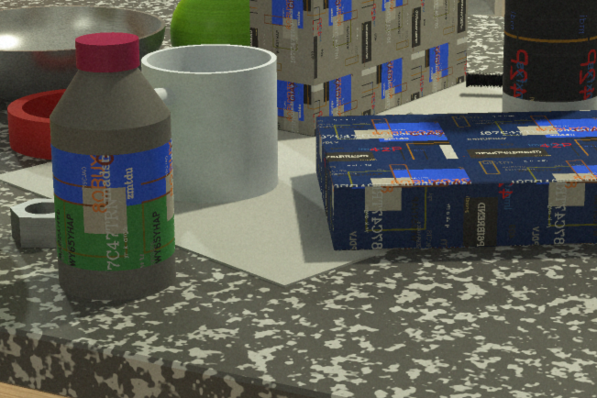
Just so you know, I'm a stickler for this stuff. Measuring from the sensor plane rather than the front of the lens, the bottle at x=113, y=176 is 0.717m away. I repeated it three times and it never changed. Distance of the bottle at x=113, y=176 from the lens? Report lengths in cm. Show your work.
Distance from the camera ~ 71.7 cm (given)
Answer: 71.7 cm
